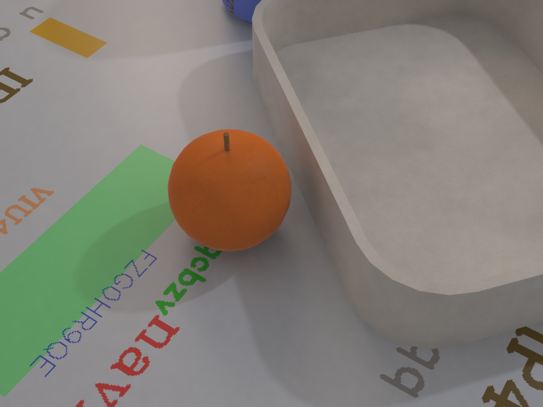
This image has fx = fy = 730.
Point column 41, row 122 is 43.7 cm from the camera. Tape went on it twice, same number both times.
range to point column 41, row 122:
43.7 cm
